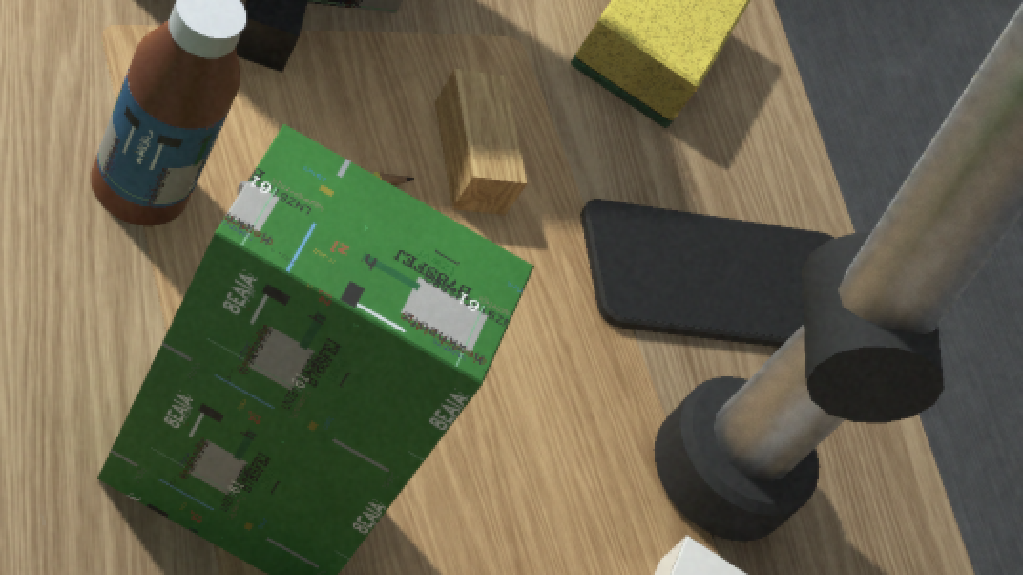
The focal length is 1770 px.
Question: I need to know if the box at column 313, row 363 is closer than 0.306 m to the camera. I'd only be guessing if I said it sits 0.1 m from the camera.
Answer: no

